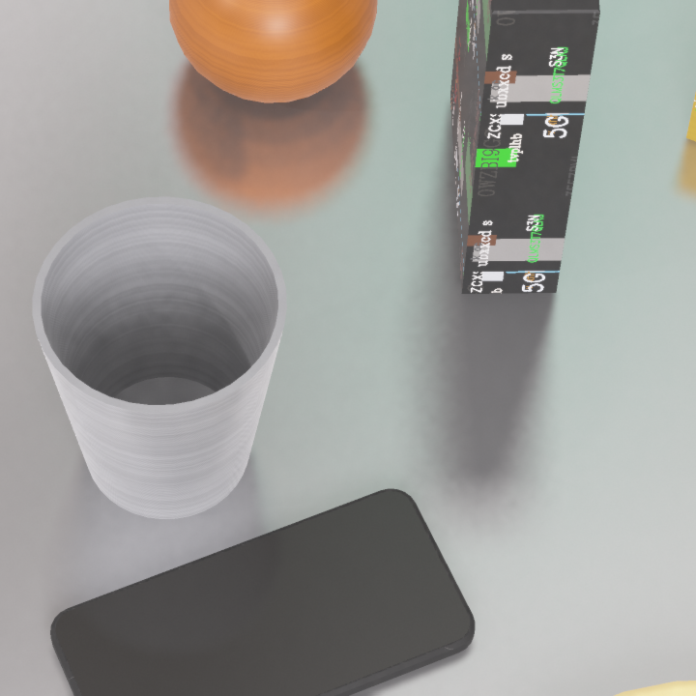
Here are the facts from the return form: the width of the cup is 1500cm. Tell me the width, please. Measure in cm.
About 8.5cm, going by the photo. Is 1500cm a typo?
